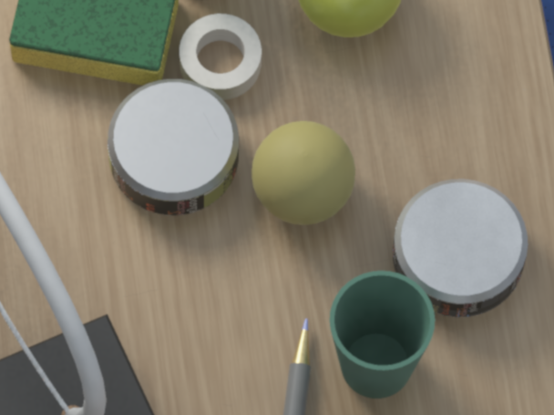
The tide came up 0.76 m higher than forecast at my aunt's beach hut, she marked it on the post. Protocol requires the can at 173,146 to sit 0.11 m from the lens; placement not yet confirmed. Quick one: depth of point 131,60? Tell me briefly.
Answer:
2.31 m or so.
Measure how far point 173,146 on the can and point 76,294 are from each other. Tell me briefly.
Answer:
Somewhere around 0.11 m.
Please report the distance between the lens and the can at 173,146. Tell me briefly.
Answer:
That's 2.29 m.
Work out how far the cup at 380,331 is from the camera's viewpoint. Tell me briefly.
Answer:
It's roughly 2.28 m from the lens.
